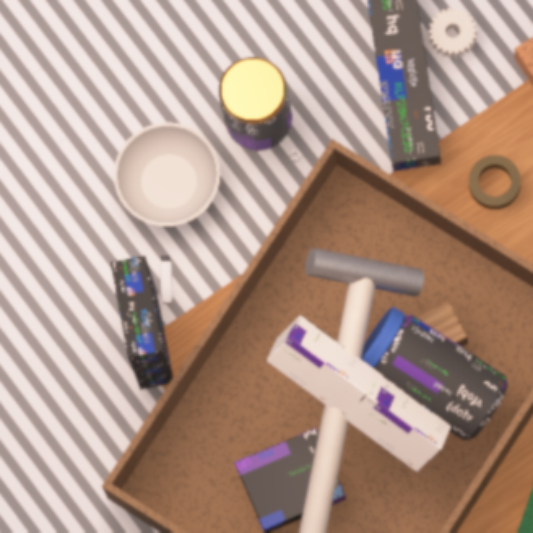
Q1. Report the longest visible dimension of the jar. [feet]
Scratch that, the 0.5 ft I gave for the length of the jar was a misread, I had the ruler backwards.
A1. 0.4

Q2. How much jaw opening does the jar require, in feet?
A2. 0.2

